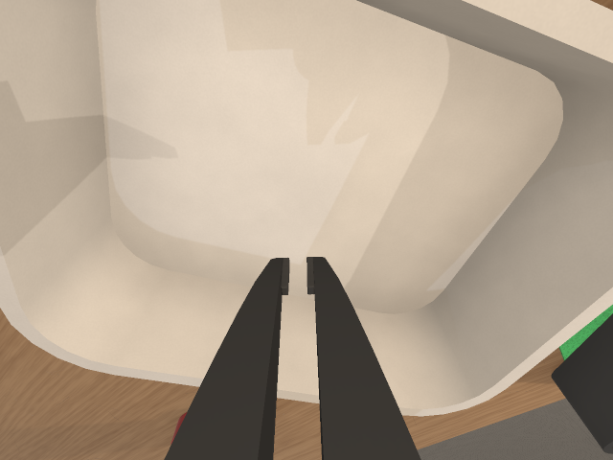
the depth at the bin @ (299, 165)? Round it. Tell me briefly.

Depth: 15cm.

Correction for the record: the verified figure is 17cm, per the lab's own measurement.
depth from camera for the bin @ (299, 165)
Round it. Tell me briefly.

The depth is 17cm.

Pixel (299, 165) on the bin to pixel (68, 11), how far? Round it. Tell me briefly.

Straight line: 11cm.

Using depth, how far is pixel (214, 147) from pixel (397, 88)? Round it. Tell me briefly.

It comes to 10cm.

